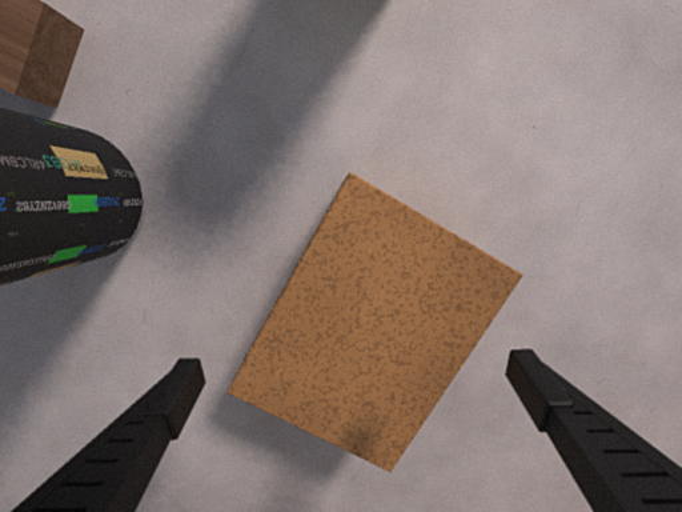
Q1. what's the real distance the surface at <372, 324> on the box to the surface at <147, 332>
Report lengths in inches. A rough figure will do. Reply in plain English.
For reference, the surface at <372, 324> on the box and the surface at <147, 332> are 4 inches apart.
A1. The segment joining the surface at <372, 324> on the box and the surface at <147, 332> has a length of 4 inches.

